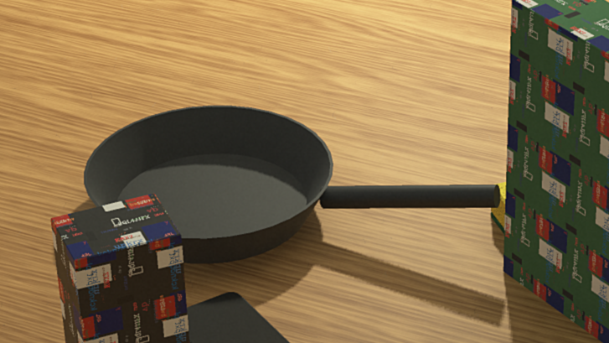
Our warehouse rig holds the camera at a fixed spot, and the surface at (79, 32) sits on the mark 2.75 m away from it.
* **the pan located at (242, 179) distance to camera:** 2.41 m
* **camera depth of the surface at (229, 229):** 2.32 m
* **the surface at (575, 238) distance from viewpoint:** 2.1 m
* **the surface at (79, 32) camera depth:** 2.75 m
